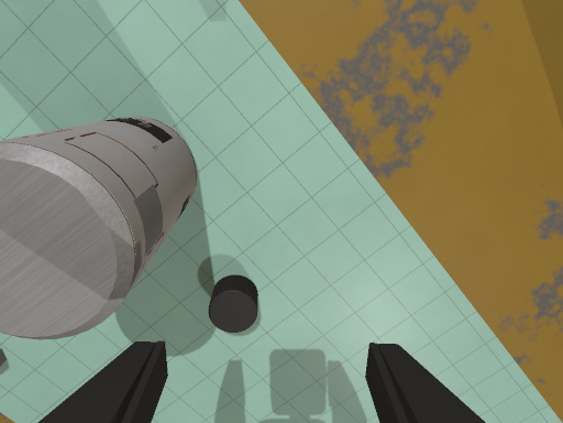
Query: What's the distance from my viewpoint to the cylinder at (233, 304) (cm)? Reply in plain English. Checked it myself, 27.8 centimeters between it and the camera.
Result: 27.8 cm, going by the figure you gave.
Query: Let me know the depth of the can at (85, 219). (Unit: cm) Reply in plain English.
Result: 12.9 cm.
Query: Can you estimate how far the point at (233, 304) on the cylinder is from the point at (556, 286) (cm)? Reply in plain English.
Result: Straight line: 27.3 cm.
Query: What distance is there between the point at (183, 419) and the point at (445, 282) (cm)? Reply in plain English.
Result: It comes to 26.5 cm.
